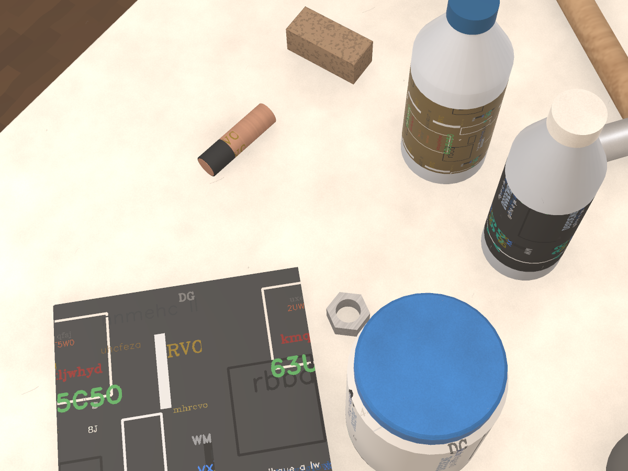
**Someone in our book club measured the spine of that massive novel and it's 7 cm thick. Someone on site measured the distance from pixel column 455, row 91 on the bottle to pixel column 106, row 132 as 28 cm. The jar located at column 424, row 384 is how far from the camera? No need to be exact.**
47 cm

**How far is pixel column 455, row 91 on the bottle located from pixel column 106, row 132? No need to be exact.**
28 cm

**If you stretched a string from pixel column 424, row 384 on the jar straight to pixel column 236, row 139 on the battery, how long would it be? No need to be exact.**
26 cm

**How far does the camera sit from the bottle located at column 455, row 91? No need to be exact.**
55 cm

